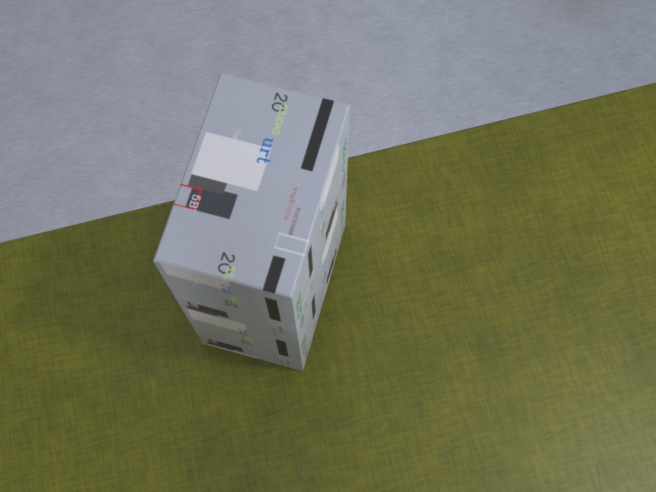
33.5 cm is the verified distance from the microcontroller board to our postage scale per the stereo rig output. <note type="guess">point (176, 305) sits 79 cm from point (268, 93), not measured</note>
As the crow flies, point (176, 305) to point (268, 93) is 17.7 cm.
